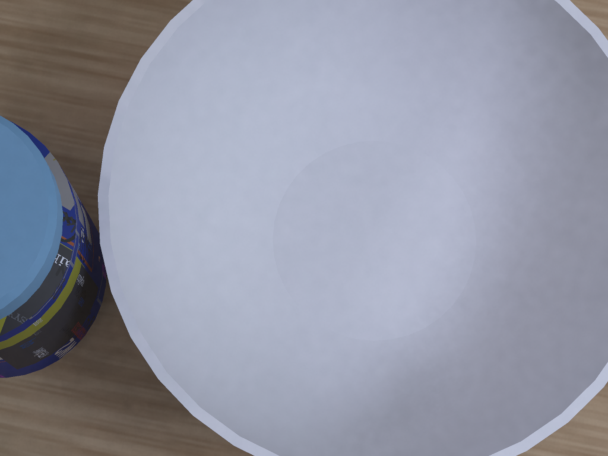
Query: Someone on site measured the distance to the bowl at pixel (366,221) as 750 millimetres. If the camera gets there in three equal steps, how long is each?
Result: That comes to 250 millimetres.
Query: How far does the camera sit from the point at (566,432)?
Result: It's 739 millimetres away.
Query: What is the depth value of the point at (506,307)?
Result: The depth is 737 millimetres.
